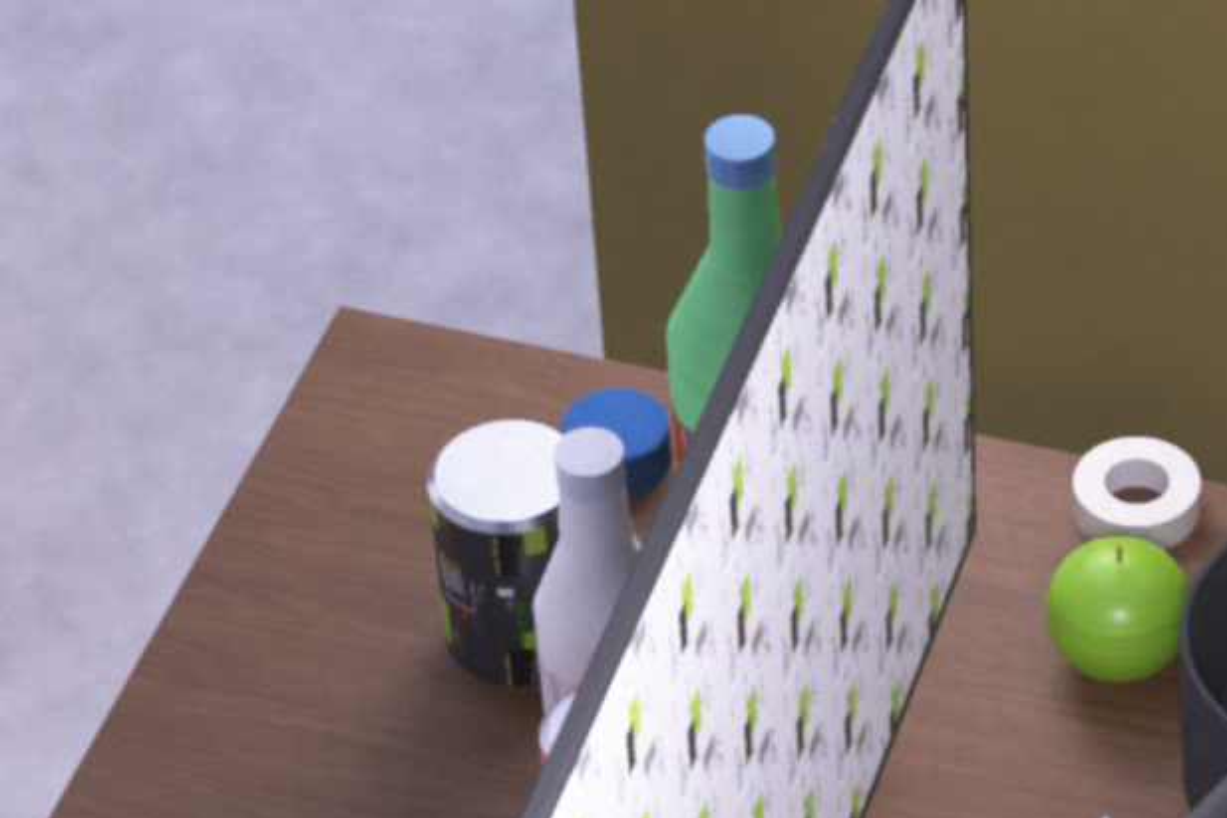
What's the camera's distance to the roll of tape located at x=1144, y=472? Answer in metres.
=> 2.61 m.
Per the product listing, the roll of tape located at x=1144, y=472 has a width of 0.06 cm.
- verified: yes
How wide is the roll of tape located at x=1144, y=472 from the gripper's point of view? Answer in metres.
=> It looks closer to 0.06 m, so I'd double-check that 0.06 cm.
